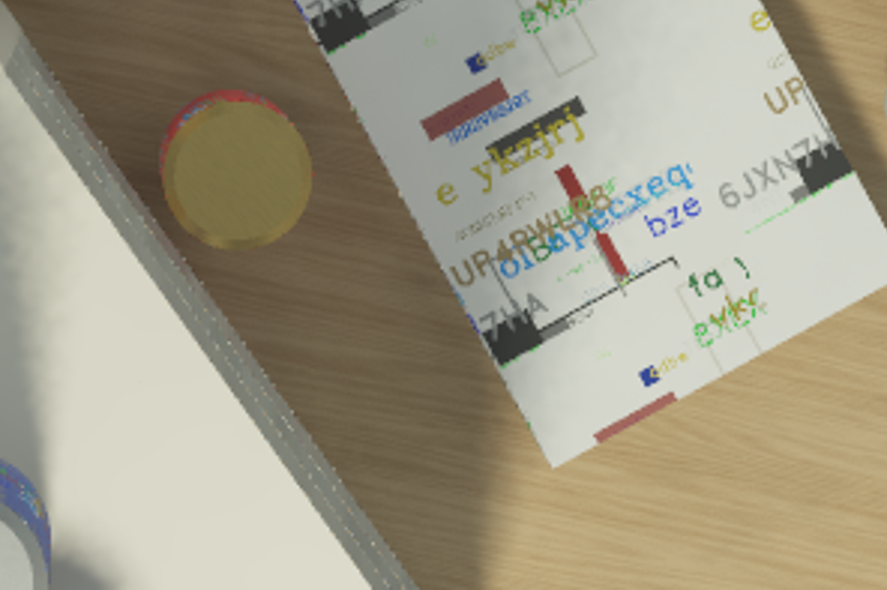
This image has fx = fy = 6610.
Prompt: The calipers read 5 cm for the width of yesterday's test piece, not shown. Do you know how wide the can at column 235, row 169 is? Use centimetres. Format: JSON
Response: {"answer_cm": 5}

